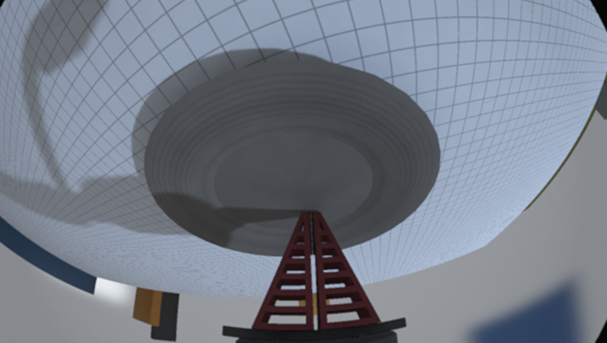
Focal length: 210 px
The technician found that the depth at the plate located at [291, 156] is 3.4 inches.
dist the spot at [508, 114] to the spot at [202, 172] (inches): 6.3
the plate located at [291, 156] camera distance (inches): 3.4
